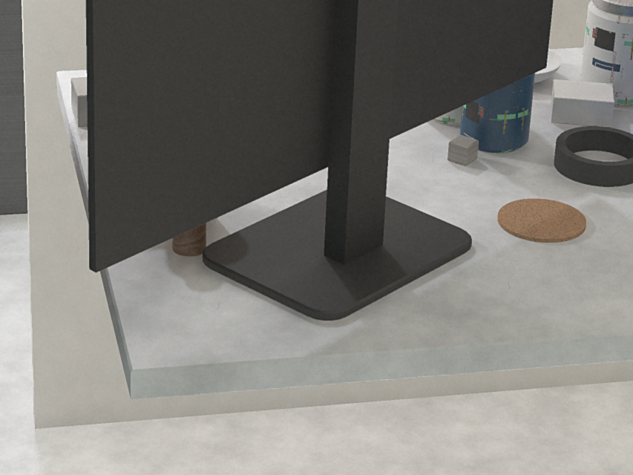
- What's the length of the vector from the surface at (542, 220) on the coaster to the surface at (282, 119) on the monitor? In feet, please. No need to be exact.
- Around 1 foot.
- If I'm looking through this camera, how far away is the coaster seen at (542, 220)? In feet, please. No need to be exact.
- Around 6 feet.
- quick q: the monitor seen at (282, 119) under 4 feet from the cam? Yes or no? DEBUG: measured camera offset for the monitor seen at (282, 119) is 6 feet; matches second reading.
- No.
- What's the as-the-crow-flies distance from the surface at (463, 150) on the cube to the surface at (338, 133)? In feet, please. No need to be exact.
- Around 1 foot.
